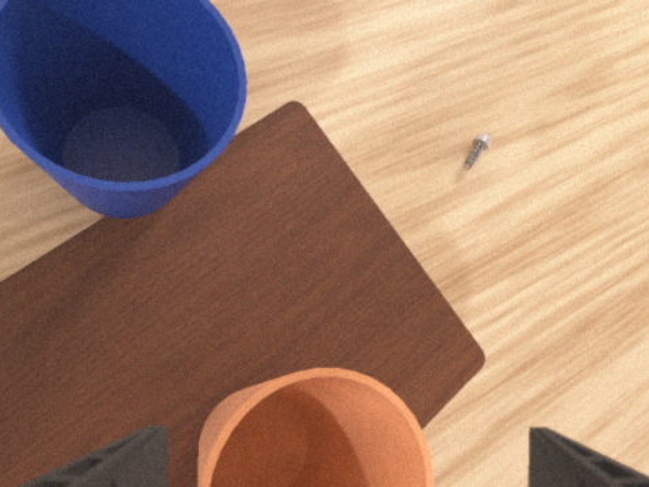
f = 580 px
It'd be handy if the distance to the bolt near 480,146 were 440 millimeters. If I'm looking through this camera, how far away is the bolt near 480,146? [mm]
377
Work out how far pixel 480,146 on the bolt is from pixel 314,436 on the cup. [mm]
210
